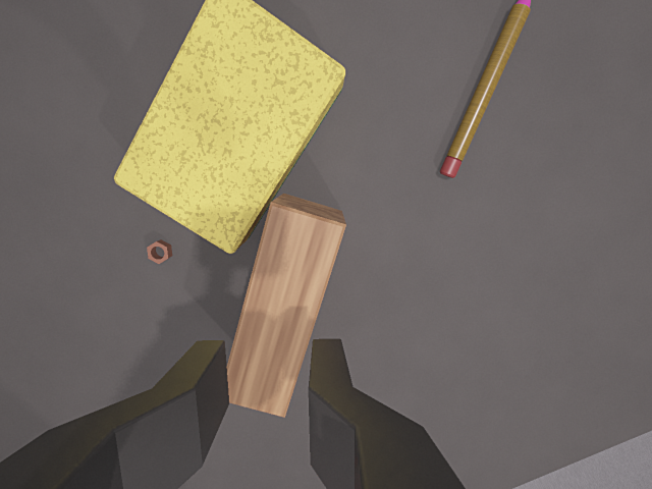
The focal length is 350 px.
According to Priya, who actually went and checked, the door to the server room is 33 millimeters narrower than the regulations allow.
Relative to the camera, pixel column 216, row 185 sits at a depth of 186 millimeters.
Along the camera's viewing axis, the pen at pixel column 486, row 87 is 200 millimeters out.
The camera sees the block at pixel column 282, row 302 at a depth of 181 millimeters.
